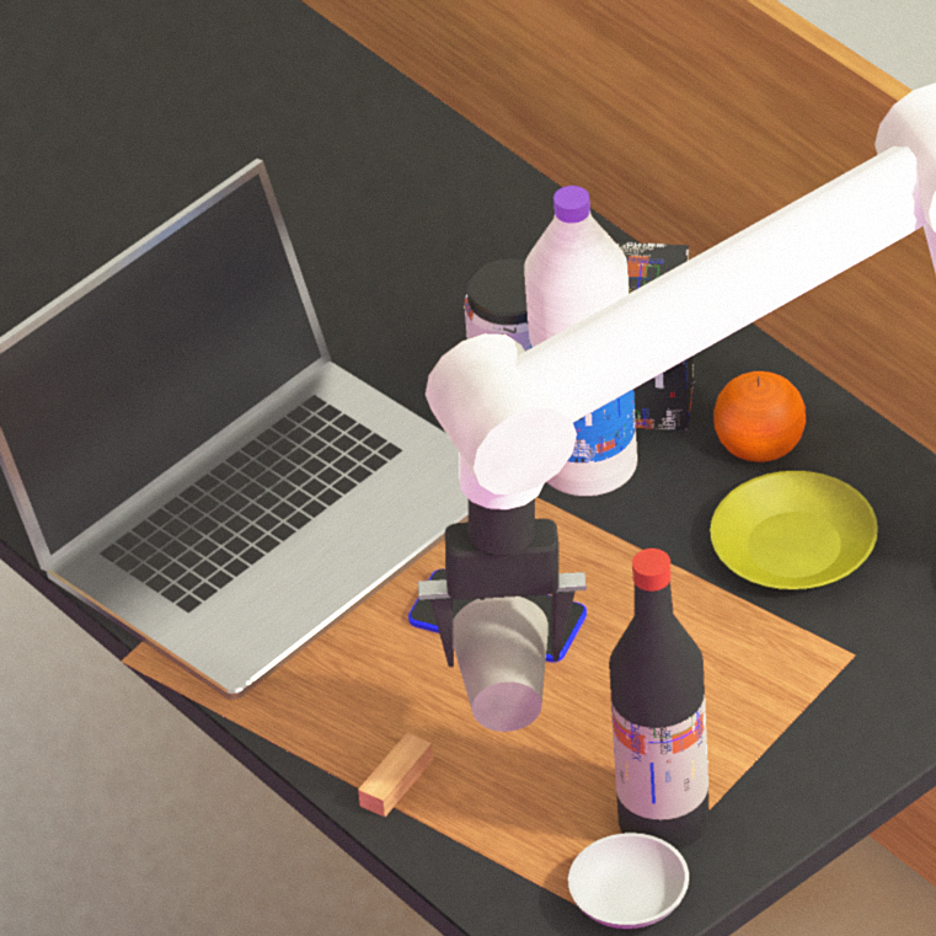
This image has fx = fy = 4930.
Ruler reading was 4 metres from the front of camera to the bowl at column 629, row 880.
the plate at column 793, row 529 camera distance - 4.3 metres
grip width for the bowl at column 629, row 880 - 0.1 metres
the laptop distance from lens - 4.4 metres
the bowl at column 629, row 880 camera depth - 4 metres
